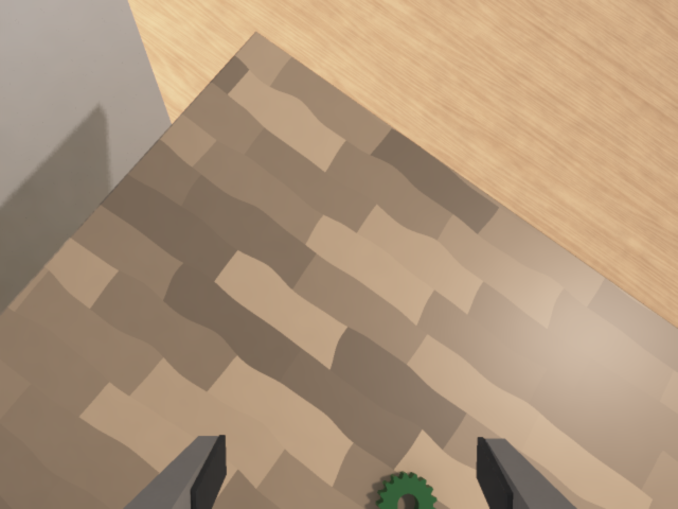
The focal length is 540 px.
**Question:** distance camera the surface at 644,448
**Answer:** 43.7 centimetres

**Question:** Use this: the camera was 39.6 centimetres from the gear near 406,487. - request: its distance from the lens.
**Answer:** 39.6 centimetres

